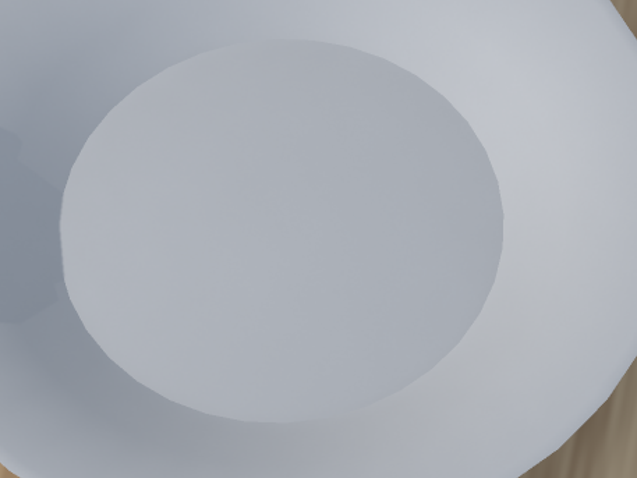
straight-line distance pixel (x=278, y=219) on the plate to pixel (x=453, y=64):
5 centimeters.
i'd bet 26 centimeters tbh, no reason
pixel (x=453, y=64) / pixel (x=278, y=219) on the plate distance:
5 centimeters.
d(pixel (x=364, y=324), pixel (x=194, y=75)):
8 centimeters.
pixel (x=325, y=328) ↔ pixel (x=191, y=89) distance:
7 centimeters.
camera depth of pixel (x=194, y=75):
68 centimeters.
